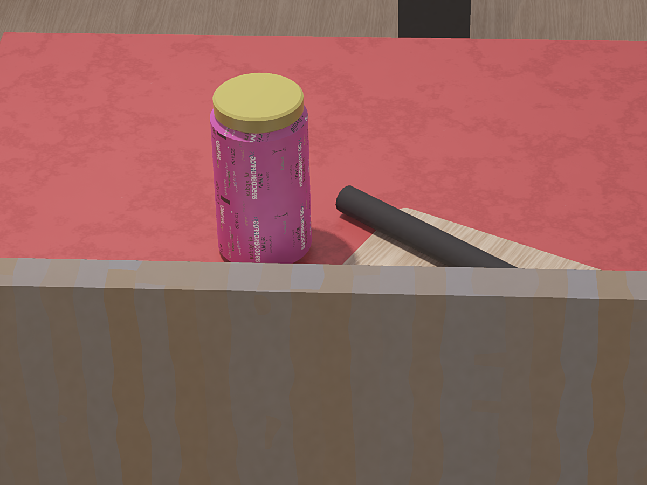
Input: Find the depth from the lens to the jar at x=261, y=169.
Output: 1.63 meters
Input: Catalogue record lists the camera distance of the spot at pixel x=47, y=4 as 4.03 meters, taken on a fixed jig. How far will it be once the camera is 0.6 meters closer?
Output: 3.43 meters
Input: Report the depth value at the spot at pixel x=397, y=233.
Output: 1.71 meters
